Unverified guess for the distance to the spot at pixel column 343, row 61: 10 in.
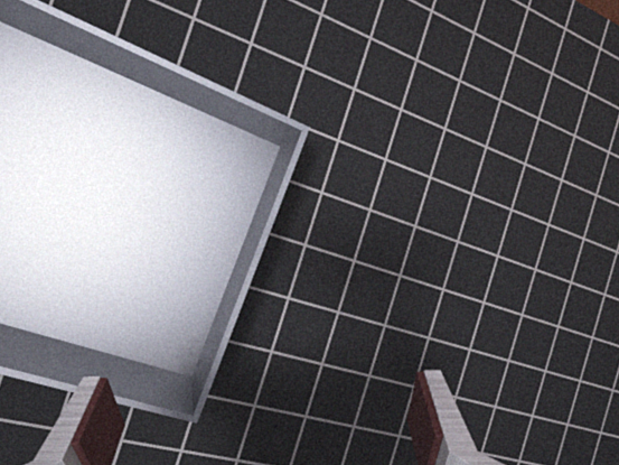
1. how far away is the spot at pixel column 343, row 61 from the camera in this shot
Close to 11 in.
